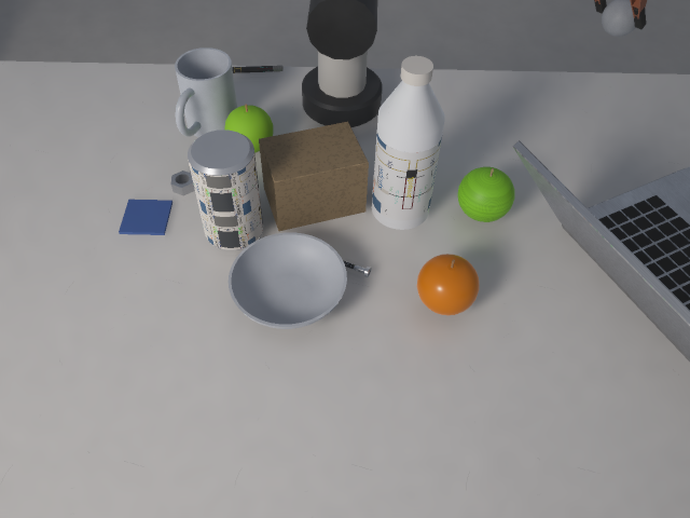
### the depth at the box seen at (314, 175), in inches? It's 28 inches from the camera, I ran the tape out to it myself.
28

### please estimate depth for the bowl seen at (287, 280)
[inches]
28.1

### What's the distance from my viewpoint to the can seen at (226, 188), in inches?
26.1

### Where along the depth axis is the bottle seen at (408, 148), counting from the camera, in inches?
26.4

